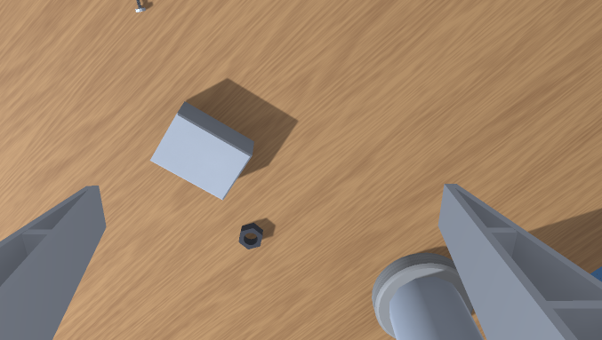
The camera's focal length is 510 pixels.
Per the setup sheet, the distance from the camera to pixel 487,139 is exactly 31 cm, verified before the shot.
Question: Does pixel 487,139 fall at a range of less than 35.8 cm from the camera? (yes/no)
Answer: Yes

